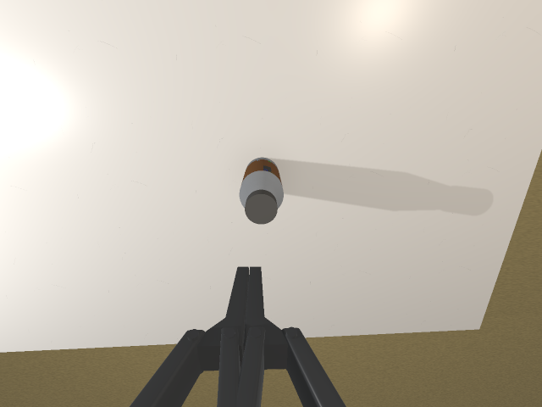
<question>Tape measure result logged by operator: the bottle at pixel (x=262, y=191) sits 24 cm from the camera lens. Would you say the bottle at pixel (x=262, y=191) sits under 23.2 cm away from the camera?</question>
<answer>No.</answer>
